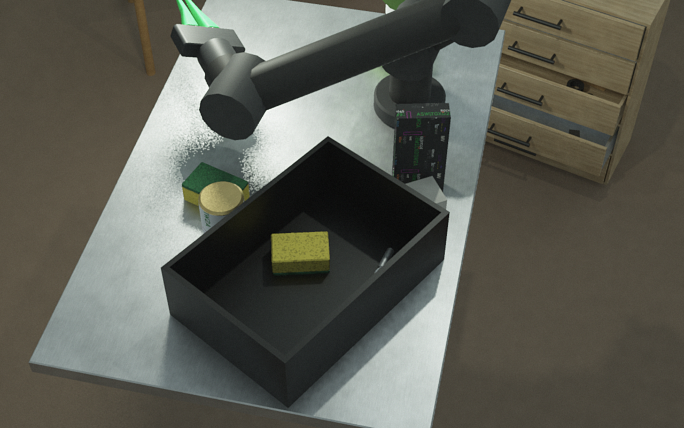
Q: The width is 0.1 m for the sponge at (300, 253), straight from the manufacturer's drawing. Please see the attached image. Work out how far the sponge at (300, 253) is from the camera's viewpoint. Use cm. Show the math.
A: Actual size = 10.0 cm (your figure)
Endpoints: (271, 254), (329, 252)
Apparent size = √((329 − 271)² + (254 − 252)²) = 58 px
Focal length ≈ 1070 px
Depth = focal length × actual size / apparent size = 1070 × 10.0 / 58 = 184.5 cm
